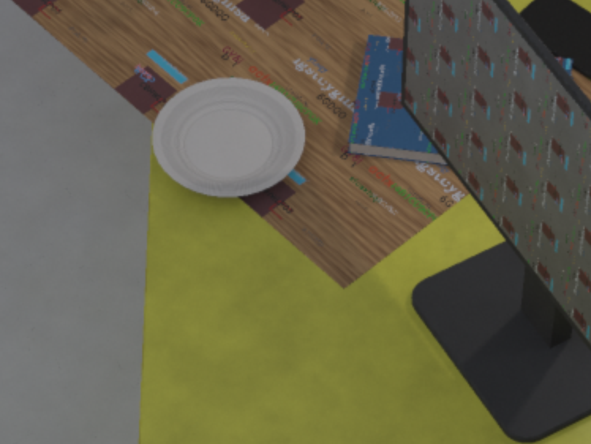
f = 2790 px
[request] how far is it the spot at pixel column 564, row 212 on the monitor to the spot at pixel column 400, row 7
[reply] Taking depth into account, the spot at pixel column 564, row 212 on the monitor and the spot at pixel column 400, row 7 are 1.8 ft apart.
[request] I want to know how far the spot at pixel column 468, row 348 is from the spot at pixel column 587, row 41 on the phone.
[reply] The spot at pixel column 587, row 41 on the phone and the spot at pixel column 468, row 348 are 1.4 ft apart.
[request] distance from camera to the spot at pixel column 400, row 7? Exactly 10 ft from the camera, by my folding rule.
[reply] Seen from the camera, the spot at pixel column 400, row 7 lies at a depth of 10 ft.
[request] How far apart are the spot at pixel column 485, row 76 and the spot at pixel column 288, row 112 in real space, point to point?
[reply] A string stretched from the spot at pixel column 485, row 76 to the spot at pixel column 288, row 112 would measure 1.3 ft.
